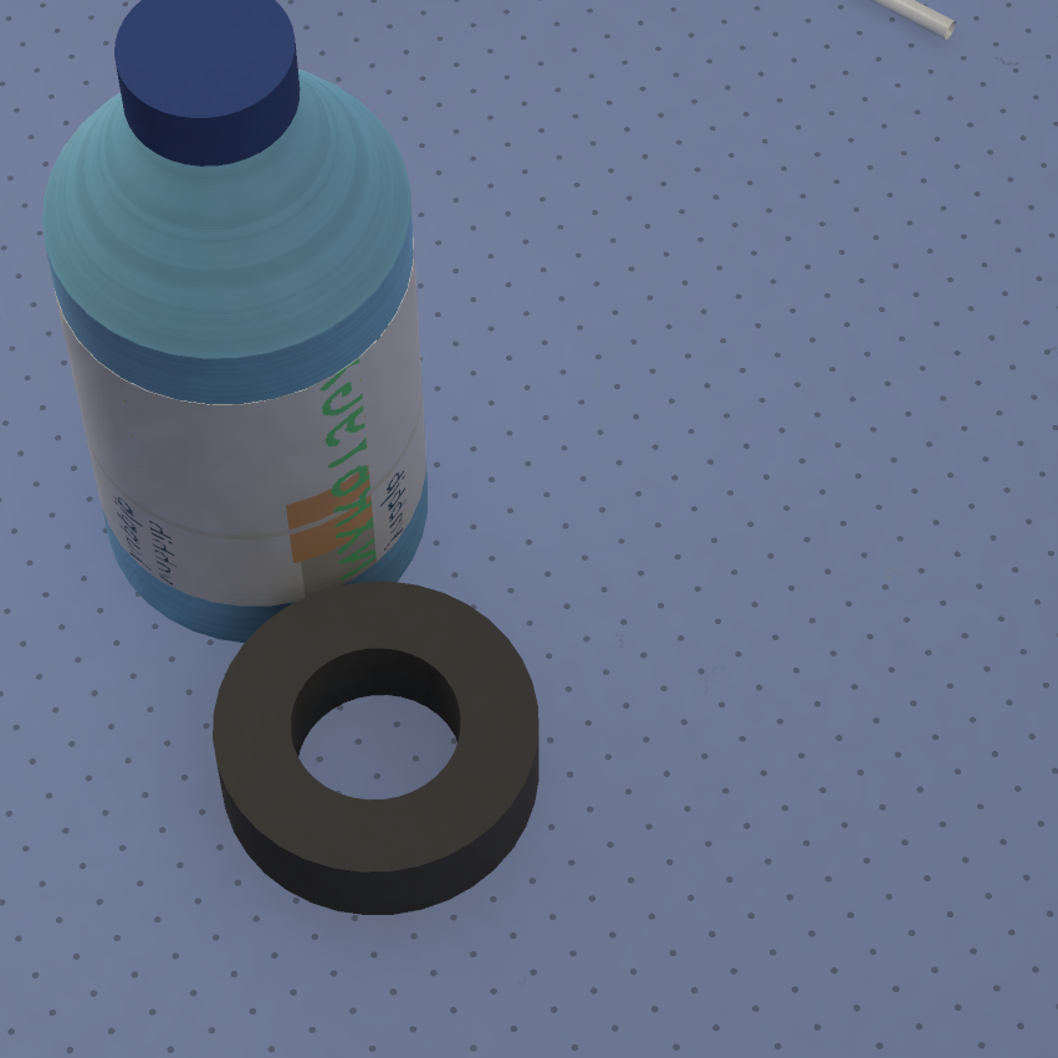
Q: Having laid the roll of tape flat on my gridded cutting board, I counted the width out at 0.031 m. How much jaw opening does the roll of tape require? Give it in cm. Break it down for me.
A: Actual size = 3.1 cm (your figure)
No estimate is needed, so the answer is 3.1 cm.
